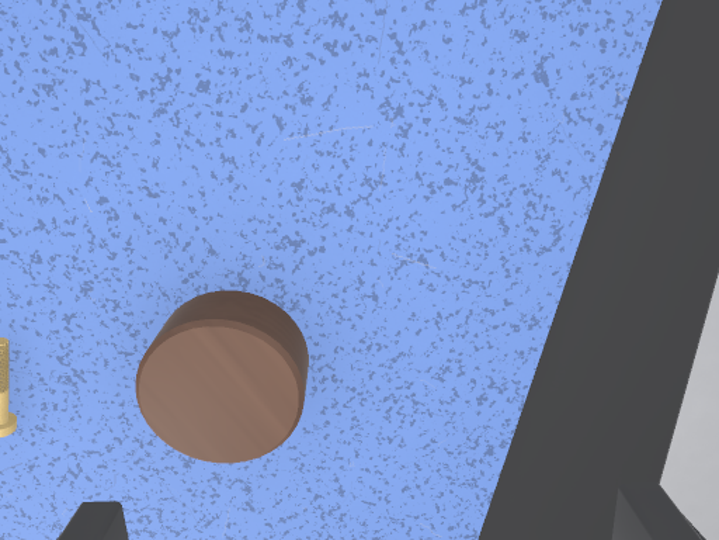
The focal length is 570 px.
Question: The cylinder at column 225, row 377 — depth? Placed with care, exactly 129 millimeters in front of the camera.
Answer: 129 millimeters

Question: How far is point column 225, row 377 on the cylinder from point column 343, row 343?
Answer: 33 millimeters

